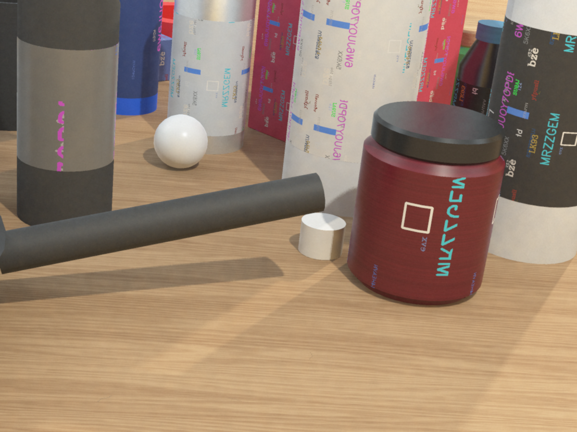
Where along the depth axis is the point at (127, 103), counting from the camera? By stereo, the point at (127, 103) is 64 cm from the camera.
64 cm.

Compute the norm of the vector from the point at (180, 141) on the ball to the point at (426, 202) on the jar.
Approx. 17.7 cm.

